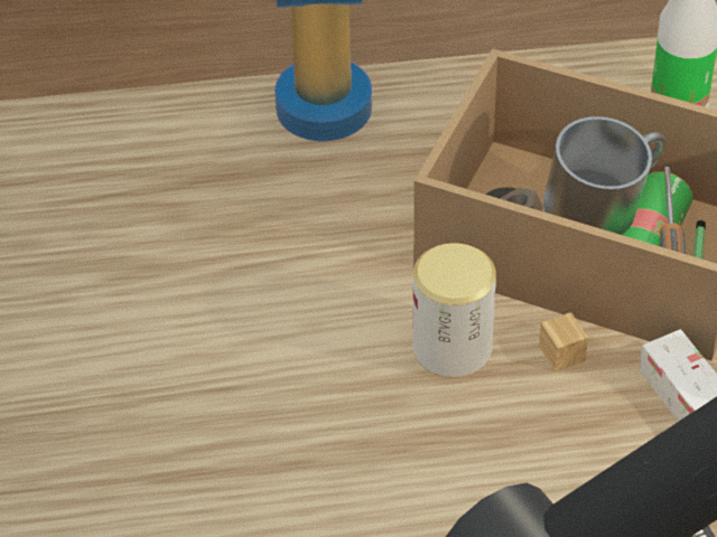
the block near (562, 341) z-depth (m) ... 1.77
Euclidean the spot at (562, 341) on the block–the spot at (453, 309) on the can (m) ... 0.12
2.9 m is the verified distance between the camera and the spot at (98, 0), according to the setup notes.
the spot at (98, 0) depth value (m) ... 2.9
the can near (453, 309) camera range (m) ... 1.58
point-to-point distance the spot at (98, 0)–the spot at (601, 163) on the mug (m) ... 1.36
